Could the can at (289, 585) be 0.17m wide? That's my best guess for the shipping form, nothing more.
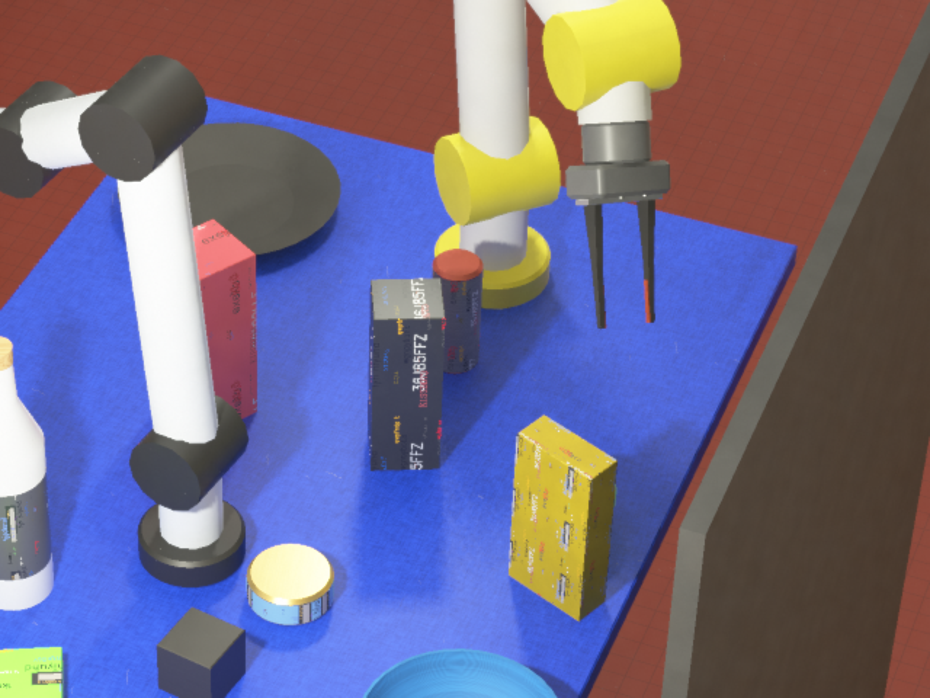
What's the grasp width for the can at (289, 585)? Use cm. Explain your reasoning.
Depth ~ 301.4 cm
Endpoints: (247, 584), (333, 584)
Span in the image = 333 - 247 = 86 px
Focal length ~ 3120 px
True span = depth * span in the image / focal length = 301.4 * 86 / 3120 = 8.3 cm
